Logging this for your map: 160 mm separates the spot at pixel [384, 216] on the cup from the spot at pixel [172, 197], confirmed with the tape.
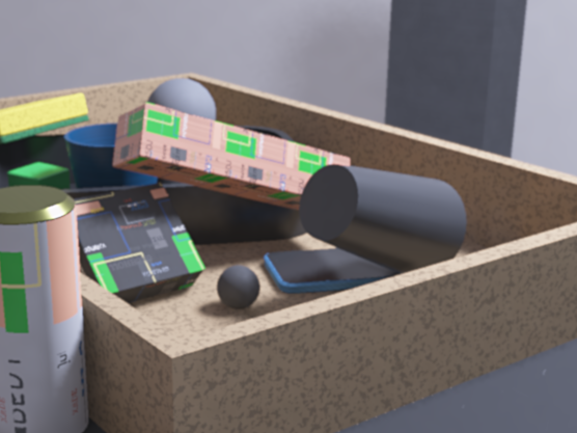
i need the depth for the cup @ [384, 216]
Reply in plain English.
That's 507 mm.
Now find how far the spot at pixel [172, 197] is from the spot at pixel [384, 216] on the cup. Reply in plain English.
The answer is 160 mm.
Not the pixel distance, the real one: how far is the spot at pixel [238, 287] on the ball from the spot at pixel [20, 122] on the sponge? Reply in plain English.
It comes to 254 mm.
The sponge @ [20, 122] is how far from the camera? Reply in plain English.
Depth: 687 mm.
